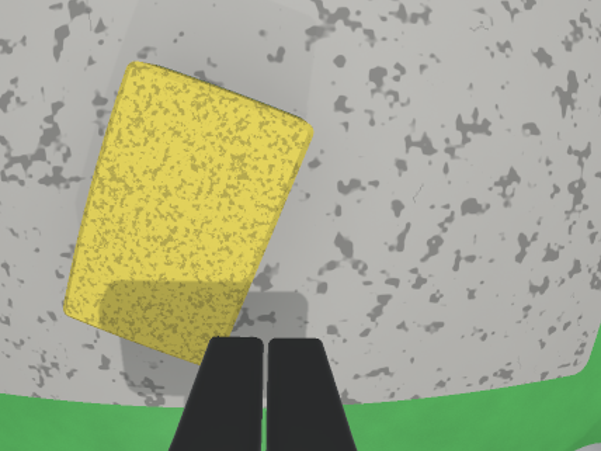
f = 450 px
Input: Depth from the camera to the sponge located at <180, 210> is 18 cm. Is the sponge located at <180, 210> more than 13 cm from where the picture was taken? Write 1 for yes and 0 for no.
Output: 1
